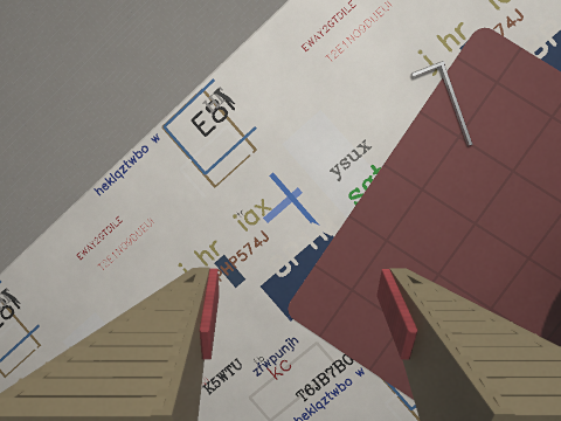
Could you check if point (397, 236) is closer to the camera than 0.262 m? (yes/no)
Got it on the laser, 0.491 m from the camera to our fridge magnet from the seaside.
No.
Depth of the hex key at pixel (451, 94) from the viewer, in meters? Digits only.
0.32
